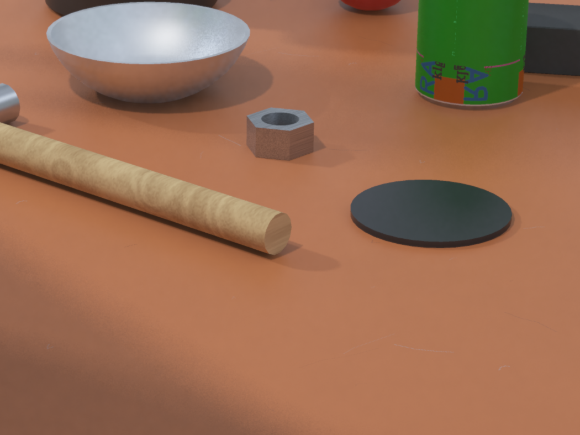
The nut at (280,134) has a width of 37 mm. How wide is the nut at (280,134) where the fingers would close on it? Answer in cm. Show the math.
Actual span: about 3.7 cm (given)
No estimate is needed, so the answer is 3.7 cm.
